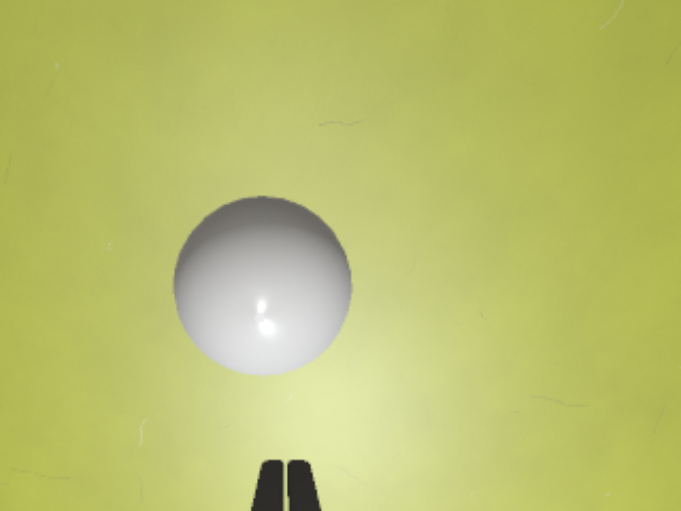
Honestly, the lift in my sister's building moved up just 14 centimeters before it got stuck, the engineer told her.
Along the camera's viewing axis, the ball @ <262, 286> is 16.6 centimeters out.
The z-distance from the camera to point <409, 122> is 22.6 centimeters.
